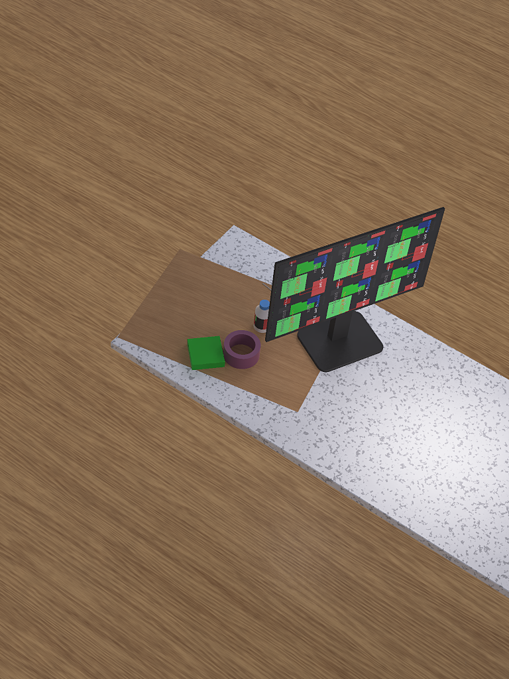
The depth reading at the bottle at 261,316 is 3.4 m.
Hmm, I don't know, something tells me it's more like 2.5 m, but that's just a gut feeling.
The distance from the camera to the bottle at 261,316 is 3.4 m.
